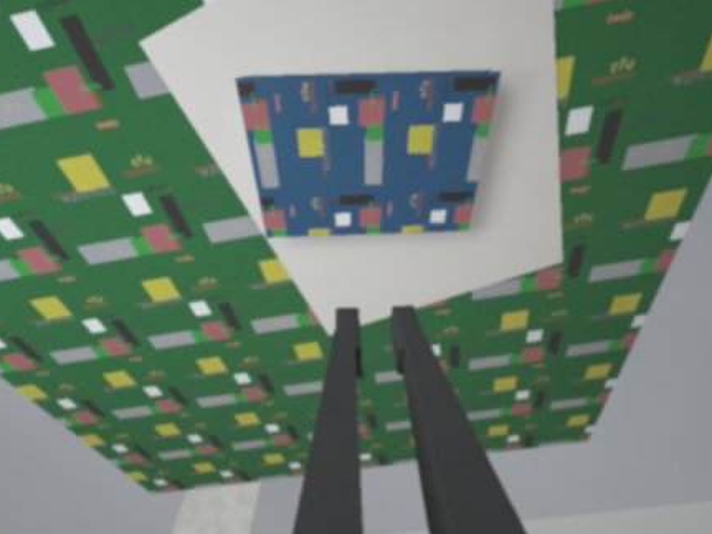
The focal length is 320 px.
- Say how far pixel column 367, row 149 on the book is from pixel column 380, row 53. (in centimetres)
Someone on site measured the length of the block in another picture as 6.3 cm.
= 8.1
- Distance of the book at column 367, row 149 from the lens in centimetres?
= 30.5
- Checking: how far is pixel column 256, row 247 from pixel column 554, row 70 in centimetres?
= 35.6
